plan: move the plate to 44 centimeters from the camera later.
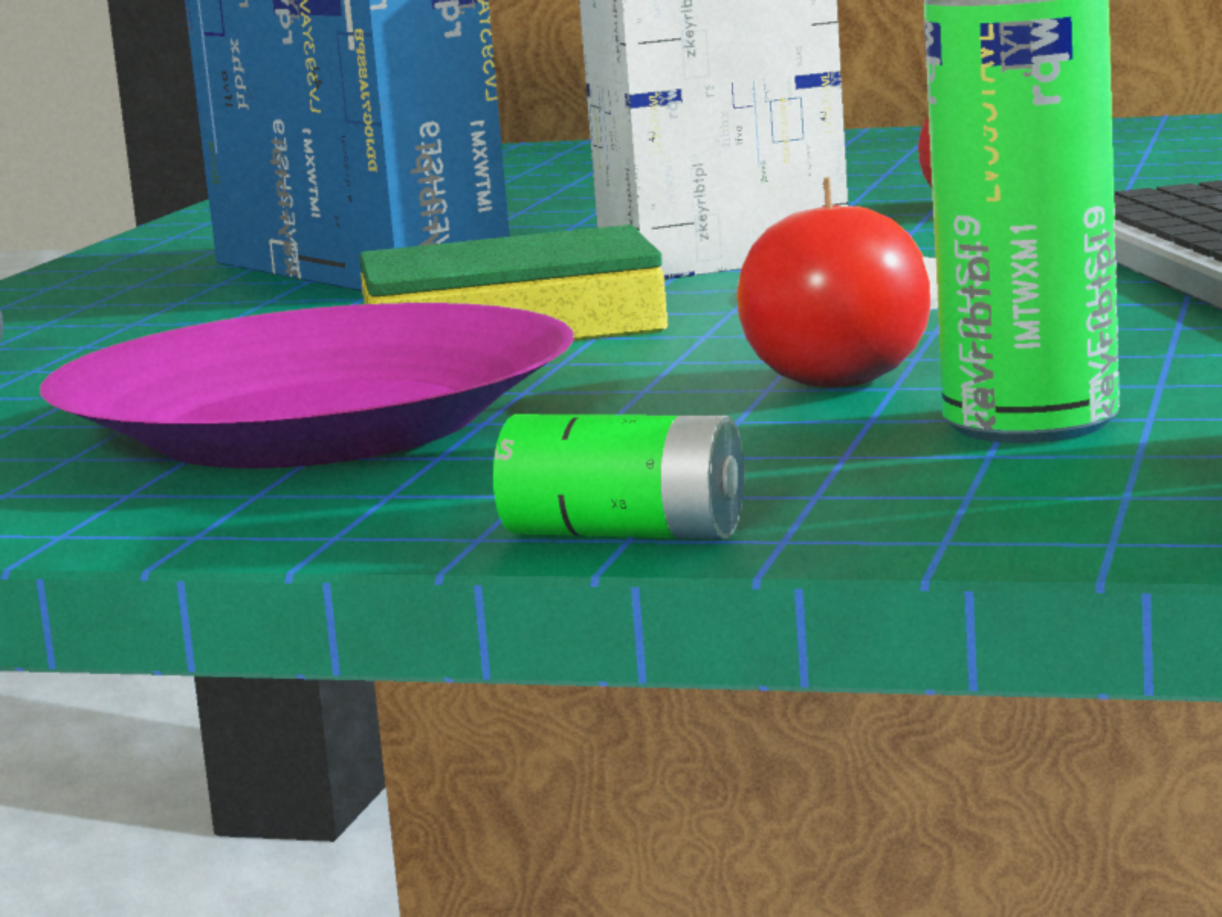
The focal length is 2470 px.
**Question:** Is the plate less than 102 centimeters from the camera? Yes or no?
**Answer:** yes

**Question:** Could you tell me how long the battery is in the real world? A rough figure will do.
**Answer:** about 7 centimeters

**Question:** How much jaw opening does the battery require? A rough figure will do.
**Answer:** about 3 centimeters

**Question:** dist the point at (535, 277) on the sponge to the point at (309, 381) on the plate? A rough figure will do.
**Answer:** about 10 centimeters

